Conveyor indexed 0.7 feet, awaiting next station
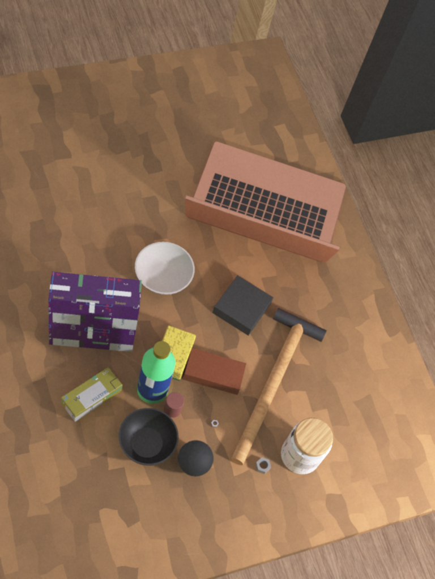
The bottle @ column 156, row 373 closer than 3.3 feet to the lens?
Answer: no
